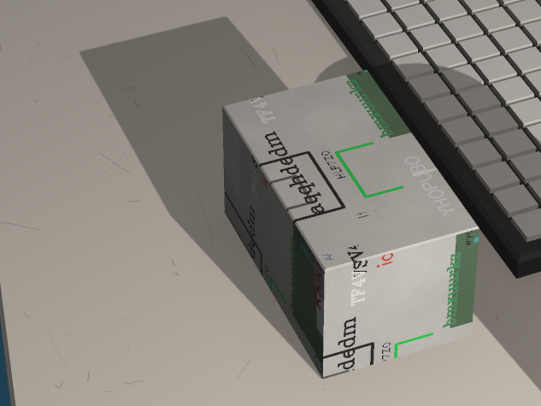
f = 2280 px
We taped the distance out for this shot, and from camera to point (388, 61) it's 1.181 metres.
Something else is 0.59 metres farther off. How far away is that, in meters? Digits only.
1.771

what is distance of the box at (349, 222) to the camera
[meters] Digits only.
1.005

